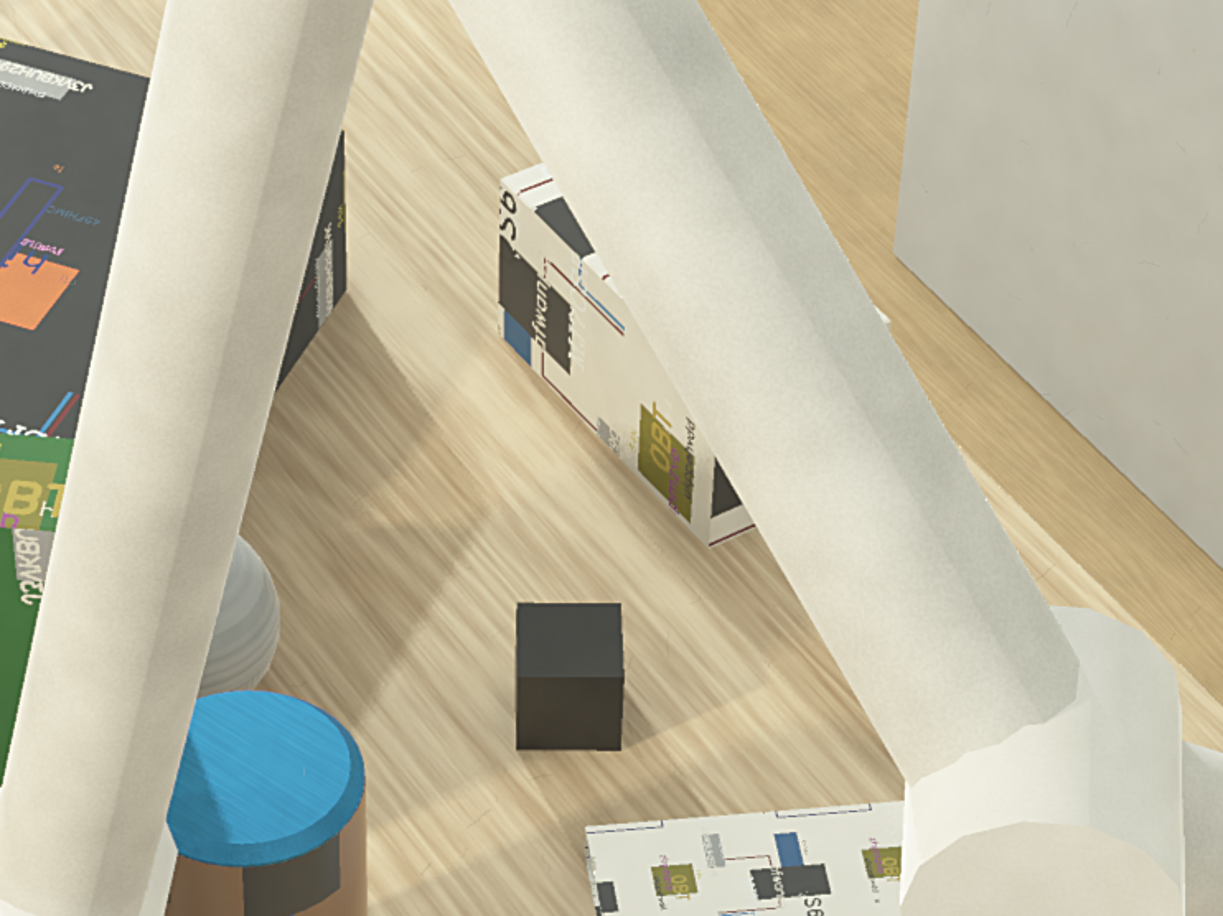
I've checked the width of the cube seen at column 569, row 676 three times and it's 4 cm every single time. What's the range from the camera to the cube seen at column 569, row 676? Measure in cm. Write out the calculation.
True size ≈ 4.0 cm (from the question)
Endpoints: (515, 677), (623, 677)
Size in pixels = 623 − 515 = 108 px
Focal length ≈ 4070 px
Depth = focal length × true size / size in pixels = 4070 × 4.0 / 108 = 150.7 cm
